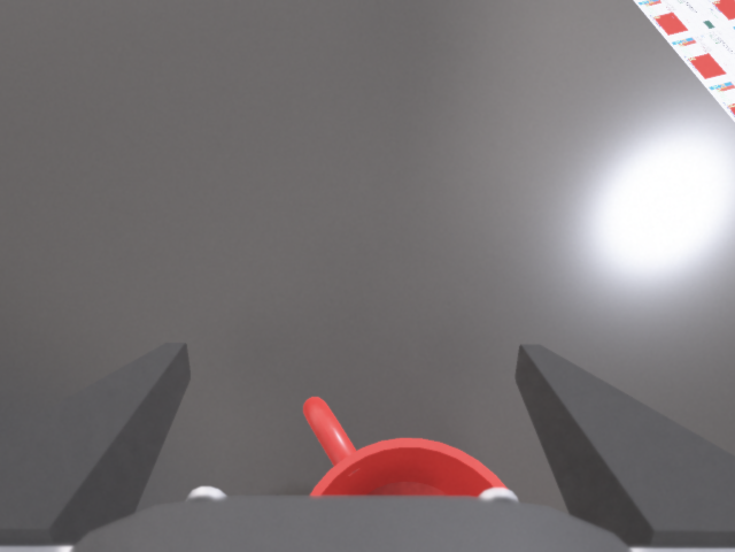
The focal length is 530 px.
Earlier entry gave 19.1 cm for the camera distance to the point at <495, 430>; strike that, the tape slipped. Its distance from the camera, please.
27.8 cm.
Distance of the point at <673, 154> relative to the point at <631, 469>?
33.3 cm.
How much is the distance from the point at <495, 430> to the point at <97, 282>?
25.7 cm.
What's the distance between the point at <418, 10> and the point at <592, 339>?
30.1 cm.
